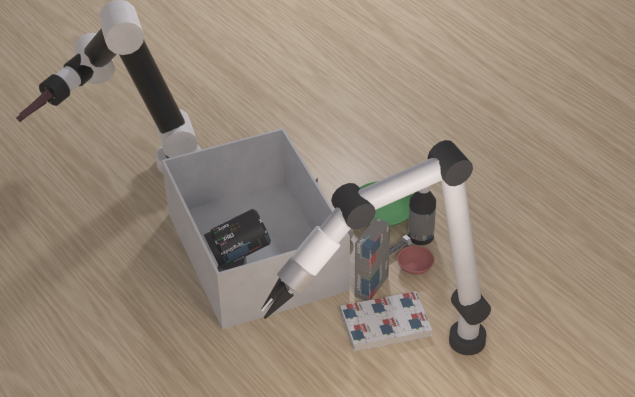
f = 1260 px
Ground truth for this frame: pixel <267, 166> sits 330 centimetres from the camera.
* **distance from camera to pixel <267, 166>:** 330 centimetres
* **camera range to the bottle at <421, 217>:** 312 centimetres
